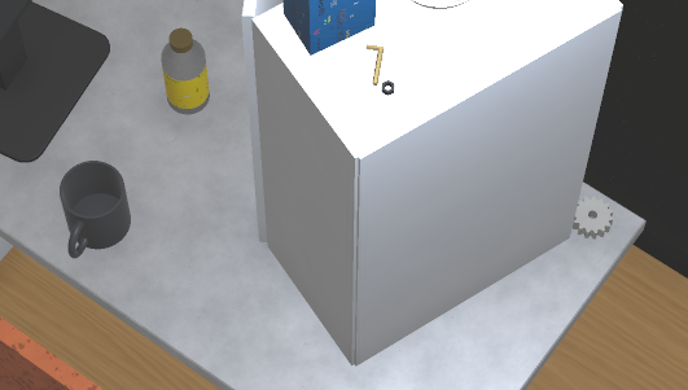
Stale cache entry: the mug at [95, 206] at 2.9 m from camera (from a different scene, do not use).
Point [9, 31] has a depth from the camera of 2.6 m.
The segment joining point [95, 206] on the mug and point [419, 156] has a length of 0.64 m.
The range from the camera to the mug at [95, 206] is 2.62 m.
